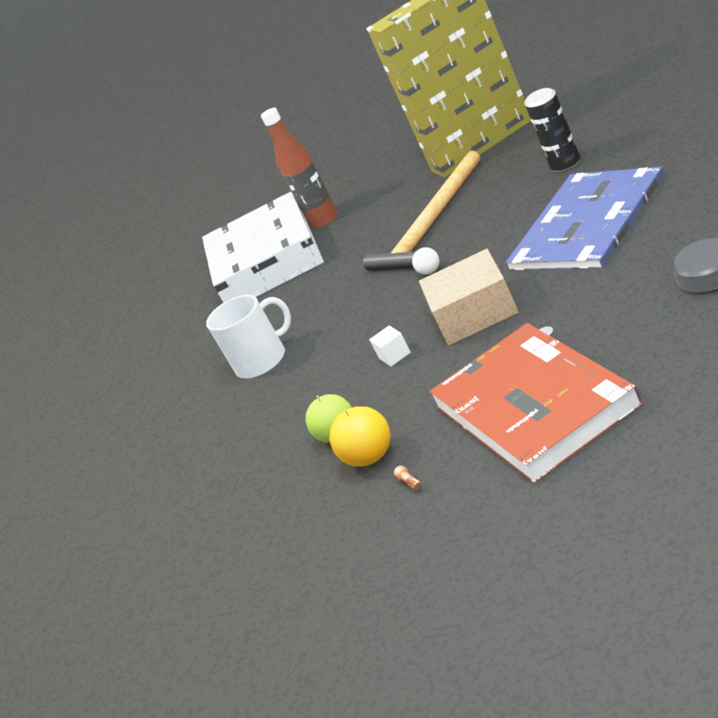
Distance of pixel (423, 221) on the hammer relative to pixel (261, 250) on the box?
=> around 0.3 meters
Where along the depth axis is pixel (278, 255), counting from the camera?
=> around 2.2 meters
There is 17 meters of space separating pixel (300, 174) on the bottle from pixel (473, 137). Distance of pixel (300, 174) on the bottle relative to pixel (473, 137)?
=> It looks closer to 0.32 meters, so I'd double-check that 17 meters.
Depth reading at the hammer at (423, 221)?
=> around 2.14 meters
